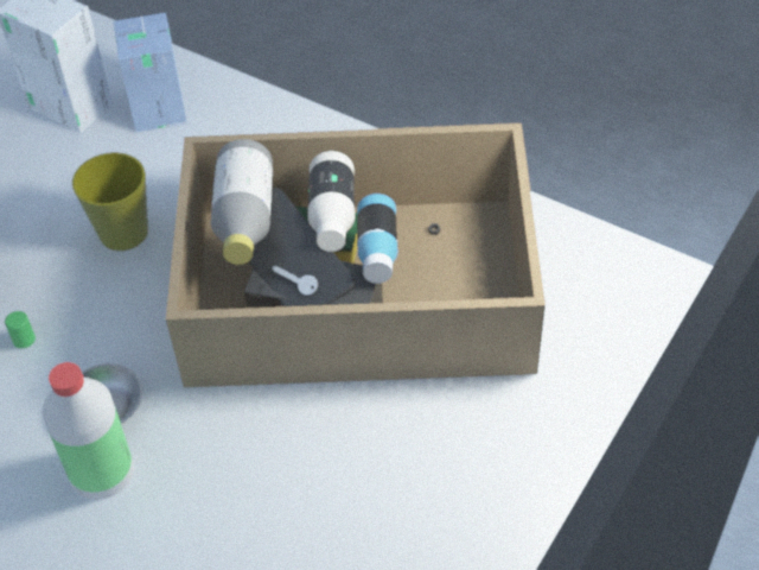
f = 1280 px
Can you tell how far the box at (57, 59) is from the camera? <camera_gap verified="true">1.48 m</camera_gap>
1.48 m
